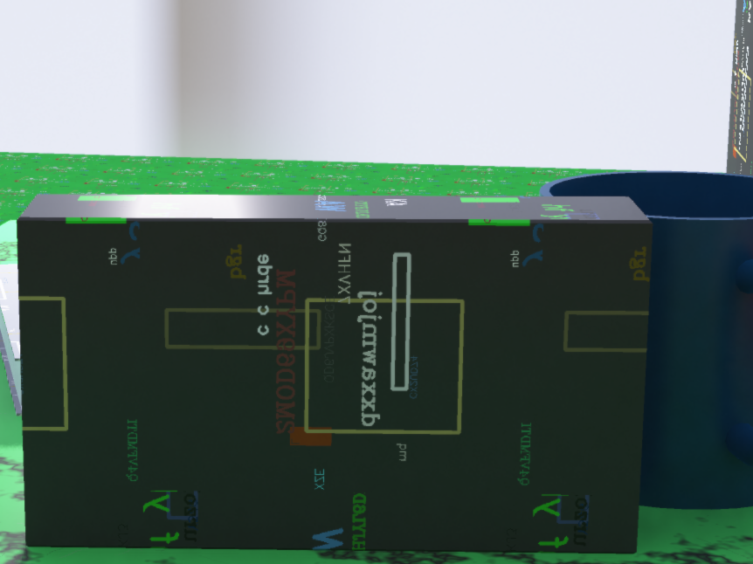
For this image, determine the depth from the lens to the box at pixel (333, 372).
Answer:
About 555 mm.
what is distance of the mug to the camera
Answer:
About 589 mm.
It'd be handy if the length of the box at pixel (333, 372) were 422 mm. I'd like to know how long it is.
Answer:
About 172 mm.
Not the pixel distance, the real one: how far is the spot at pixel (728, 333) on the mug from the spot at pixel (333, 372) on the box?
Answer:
About 123 mm.
